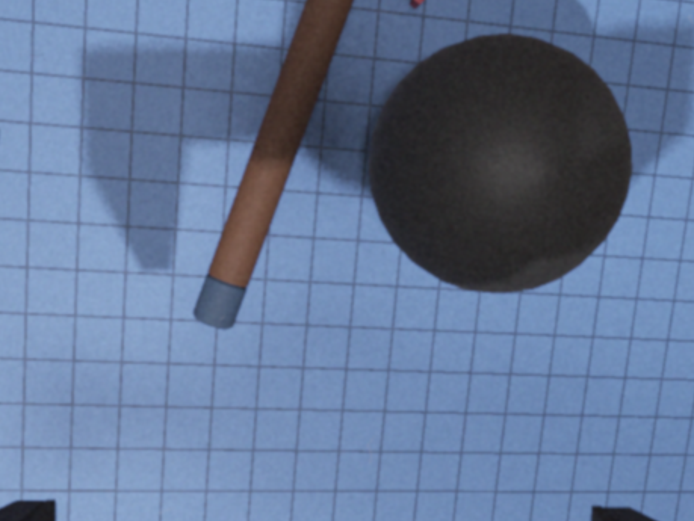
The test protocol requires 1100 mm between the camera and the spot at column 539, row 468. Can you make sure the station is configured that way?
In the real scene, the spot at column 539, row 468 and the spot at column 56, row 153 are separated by 180 mm, point to point.
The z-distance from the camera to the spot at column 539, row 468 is 258 mm.
